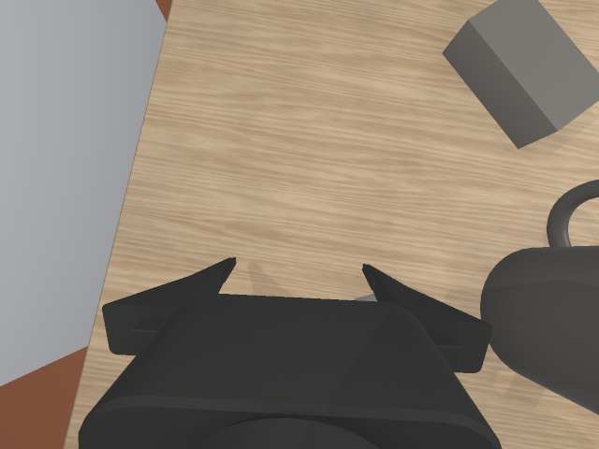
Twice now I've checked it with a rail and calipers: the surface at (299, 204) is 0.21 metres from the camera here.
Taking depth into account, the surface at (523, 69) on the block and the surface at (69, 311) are 0.951 metres apart.
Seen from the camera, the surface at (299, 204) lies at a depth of 0.21 metres.
